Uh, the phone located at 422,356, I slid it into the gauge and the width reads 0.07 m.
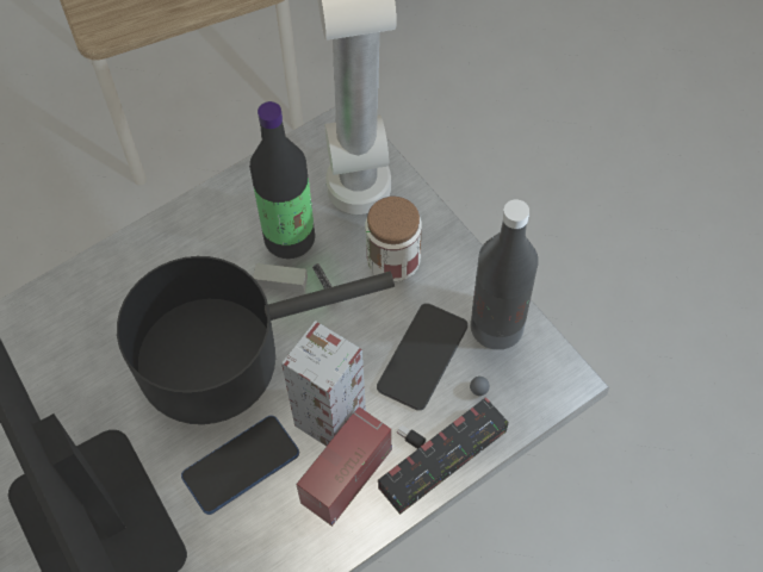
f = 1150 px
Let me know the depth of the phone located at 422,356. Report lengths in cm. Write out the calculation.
Real size = 7.0 cm, as given
Opposite edges: (399, 344), (444, 368)
Size in the image = sqrt((444 - 399)^2 + (368 - 344)^2) = 51 px
Distance from the camera = focal length * real size / size in the image = 1150 * 7.0 / 51 = 157.8 cm
